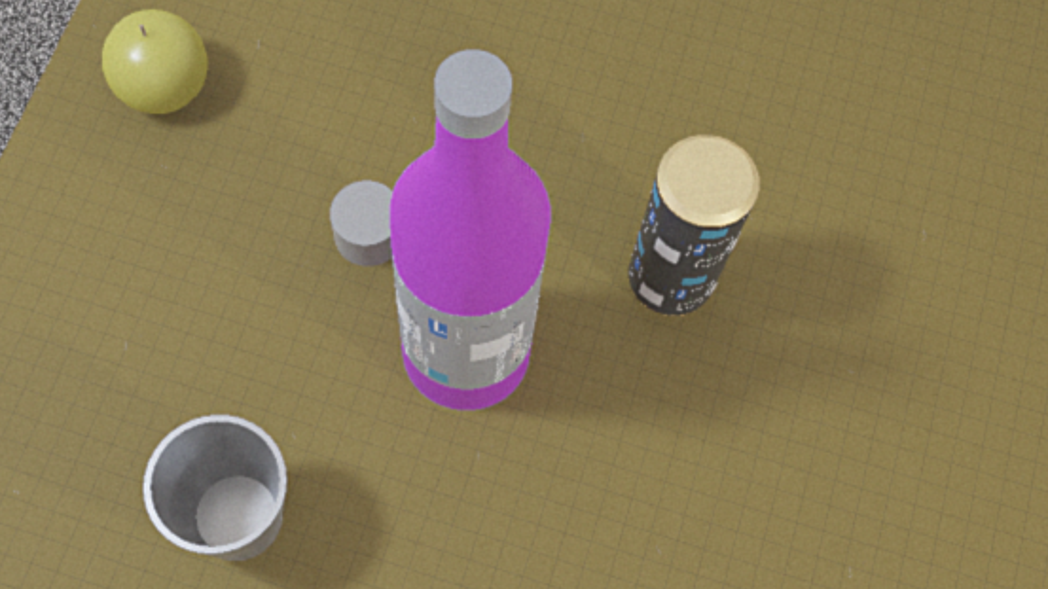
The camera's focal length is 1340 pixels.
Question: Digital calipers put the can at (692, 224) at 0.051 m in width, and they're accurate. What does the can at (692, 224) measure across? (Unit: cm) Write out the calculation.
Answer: Real span ~ 5.1 cm (as stated)
There's nothing to calculate: the width is 5.1 cm.
